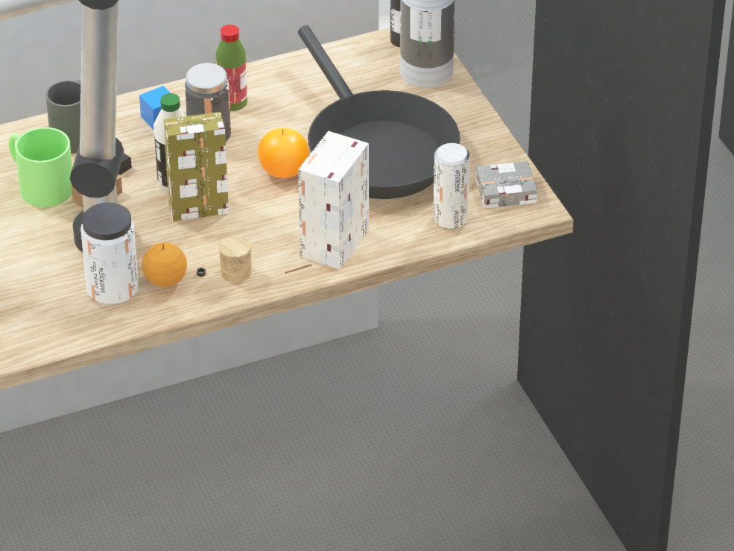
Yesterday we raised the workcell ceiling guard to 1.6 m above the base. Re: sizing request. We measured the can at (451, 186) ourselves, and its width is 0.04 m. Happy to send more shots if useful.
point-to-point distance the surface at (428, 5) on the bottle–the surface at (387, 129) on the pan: 0.16 m
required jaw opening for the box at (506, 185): 0.07 m
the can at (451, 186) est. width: 0.04 m
